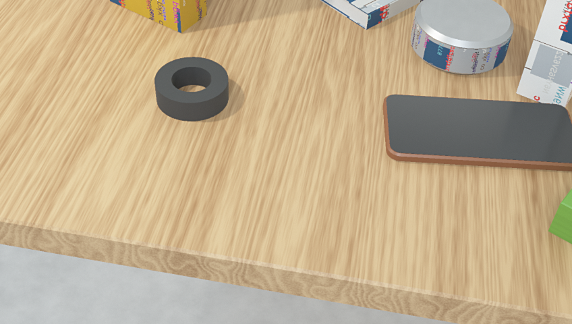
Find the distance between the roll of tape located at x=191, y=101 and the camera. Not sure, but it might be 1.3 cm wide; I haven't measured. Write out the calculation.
Physical span: about 5.7 cm
Opposite edges: (155, 89), (228, 89)
Span in the image = 228 - 155 = 73 px
Focal length: about 750 px
Distance = focal length * physical span / span in the image = 750 * 5.7 / 73 = 58.6 cm
